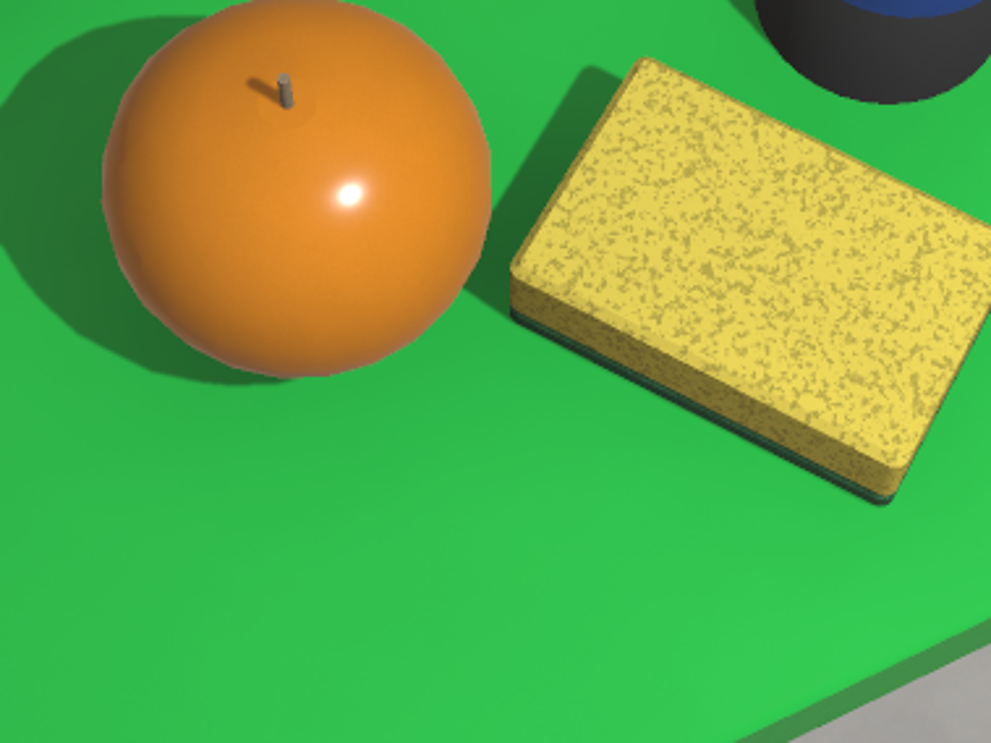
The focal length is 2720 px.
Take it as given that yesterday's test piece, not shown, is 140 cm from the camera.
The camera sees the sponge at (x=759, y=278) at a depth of 57 cm.
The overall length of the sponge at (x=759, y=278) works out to 9.3 cm.
